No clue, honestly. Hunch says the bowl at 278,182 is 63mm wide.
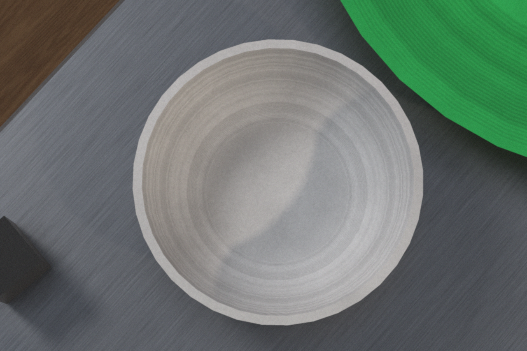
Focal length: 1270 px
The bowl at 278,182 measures 94mm across.
